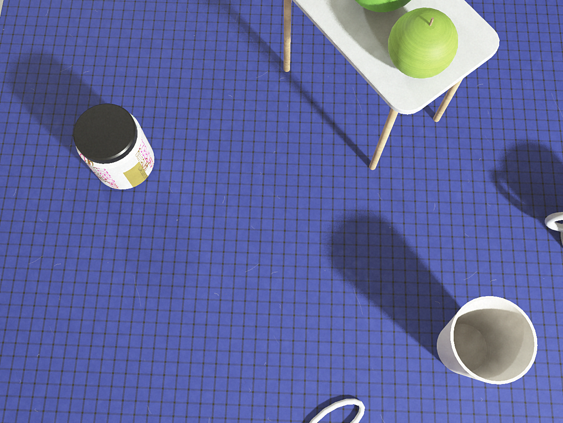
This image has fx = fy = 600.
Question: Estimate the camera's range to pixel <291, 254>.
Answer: 77.8 centimeters

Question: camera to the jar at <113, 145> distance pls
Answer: 71.2 centimeters

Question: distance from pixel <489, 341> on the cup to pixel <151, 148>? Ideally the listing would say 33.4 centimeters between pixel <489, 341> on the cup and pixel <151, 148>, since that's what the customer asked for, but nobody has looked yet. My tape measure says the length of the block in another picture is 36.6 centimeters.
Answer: 50.3 centimeters

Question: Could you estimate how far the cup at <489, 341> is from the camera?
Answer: 73.2 centimeters

